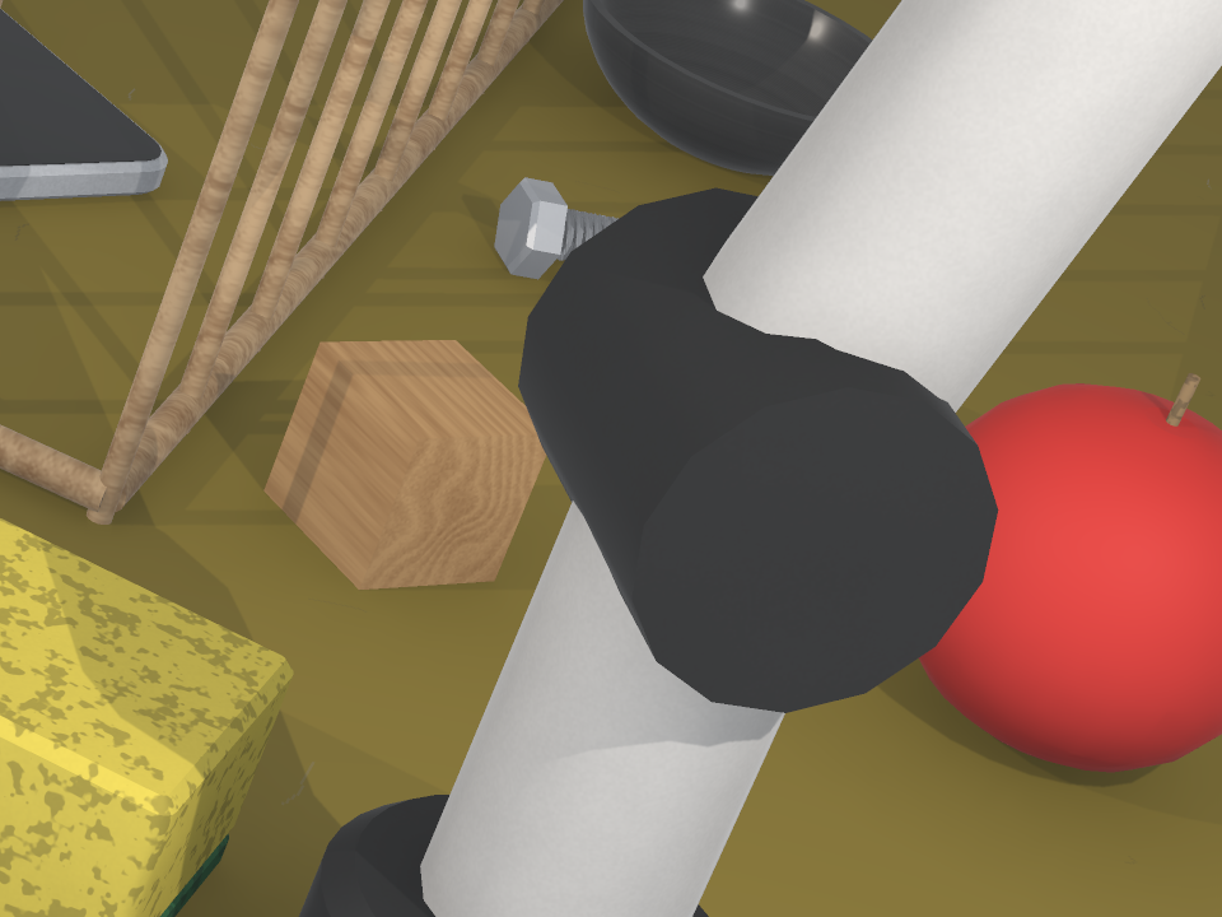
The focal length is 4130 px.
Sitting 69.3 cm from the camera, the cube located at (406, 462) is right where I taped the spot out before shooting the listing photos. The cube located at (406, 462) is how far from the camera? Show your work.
Depth ≈ 69.3 cm (from the question)
No estimate is needed, so the answer is 69.3 cm.
